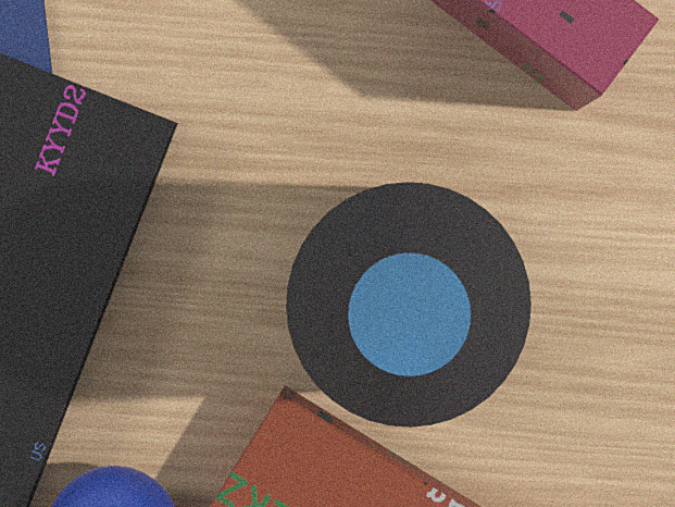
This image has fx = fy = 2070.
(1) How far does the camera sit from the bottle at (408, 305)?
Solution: 50.6 centimeters.
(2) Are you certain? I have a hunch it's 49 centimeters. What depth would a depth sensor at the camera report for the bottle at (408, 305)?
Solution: 50.6 centimeters.
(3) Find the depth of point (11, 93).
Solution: 68.3 centimeters.
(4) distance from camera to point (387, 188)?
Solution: 56 centimeters.
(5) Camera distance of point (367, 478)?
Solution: 66.5 centimeters.
